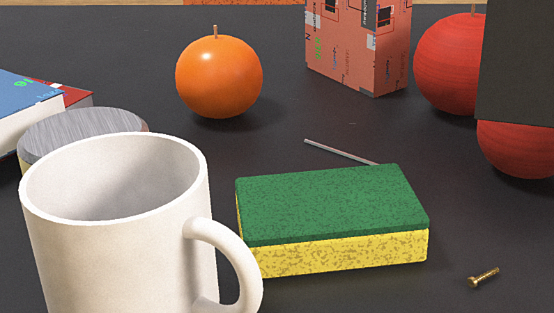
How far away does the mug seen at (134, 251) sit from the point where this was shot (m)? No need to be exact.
0.3
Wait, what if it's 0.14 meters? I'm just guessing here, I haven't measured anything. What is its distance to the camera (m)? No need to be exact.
0.3
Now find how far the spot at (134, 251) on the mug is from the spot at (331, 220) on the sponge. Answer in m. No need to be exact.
0.12
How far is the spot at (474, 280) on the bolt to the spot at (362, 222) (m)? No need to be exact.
0.07
